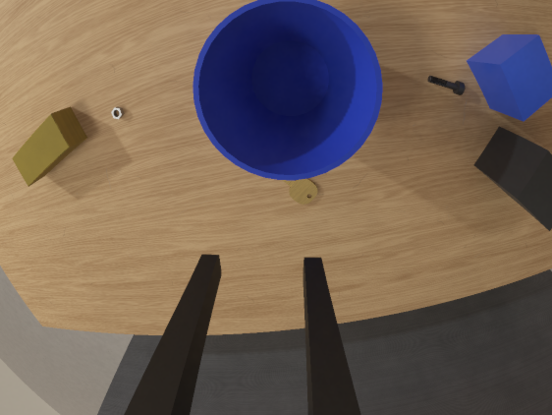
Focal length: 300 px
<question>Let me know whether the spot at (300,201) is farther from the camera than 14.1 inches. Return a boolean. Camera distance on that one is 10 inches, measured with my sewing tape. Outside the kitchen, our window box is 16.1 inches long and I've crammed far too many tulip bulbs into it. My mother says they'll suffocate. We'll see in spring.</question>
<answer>False</answer>
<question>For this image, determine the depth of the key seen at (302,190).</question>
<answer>The depth is 9.8 inches.</answer>
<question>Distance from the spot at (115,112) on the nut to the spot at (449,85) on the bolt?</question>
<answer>I get 10.7 inches.</answer>
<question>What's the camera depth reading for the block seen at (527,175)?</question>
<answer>Depth: 6.5 inches.</answer>
